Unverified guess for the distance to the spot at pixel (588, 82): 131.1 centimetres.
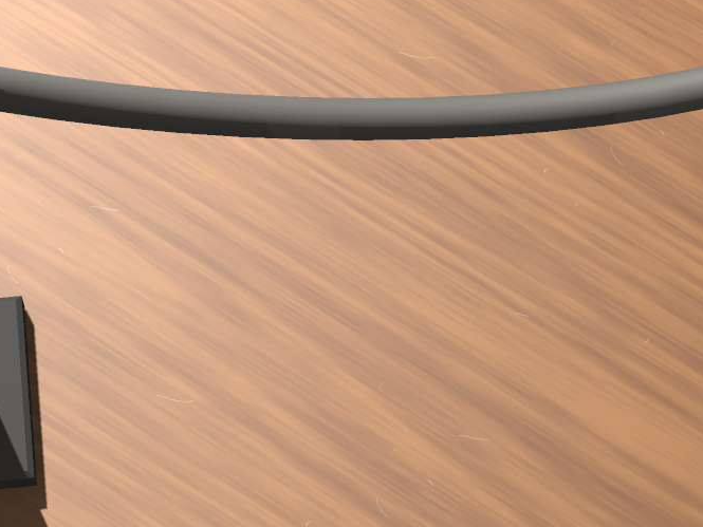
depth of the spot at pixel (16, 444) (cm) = 108.7
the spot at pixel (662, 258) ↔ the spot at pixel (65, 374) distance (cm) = 21.8
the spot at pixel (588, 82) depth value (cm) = 114.9
